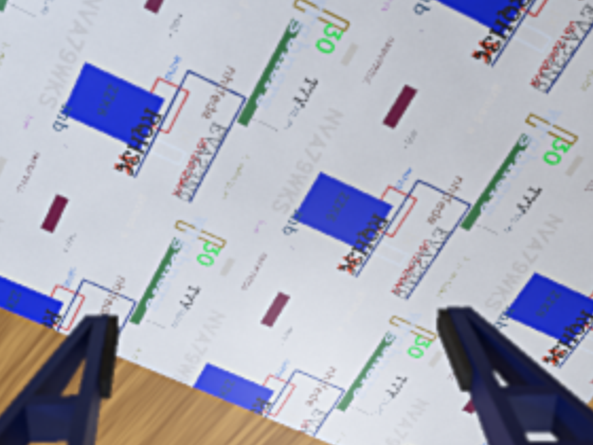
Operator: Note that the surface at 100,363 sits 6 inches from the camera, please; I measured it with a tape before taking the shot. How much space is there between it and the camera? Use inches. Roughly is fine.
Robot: 6
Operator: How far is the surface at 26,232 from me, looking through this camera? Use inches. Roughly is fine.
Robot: 12
